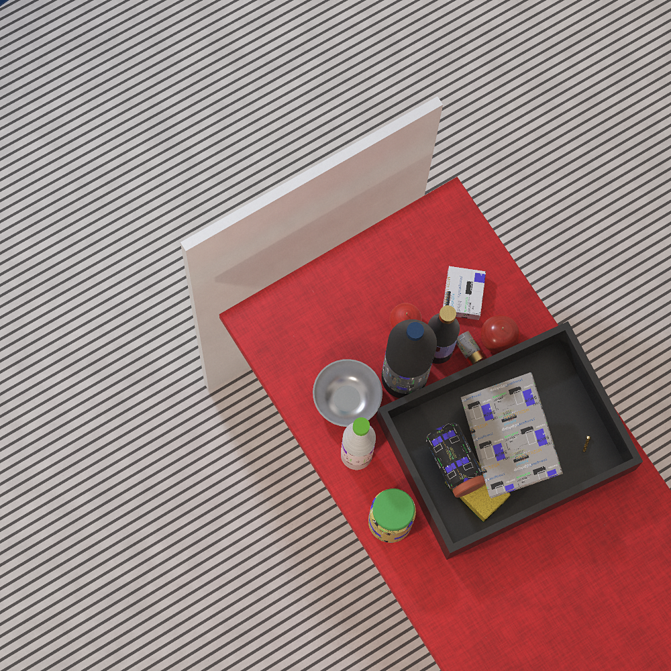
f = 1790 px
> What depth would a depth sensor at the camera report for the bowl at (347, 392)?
3.41 m
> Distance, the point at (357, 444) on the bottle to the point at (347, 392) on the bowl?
0.21 m
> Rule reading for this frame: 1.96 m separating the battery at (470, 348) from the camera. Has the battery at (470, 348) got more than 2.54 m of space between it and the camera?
no
